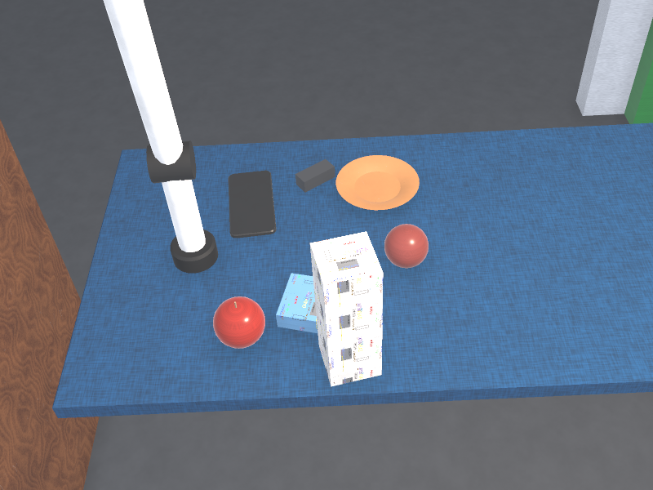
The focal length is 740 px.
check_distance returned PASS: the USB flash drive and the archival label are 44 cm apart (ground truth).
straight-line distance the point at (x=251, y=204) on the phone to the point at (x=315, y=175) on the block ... 11.9 cm
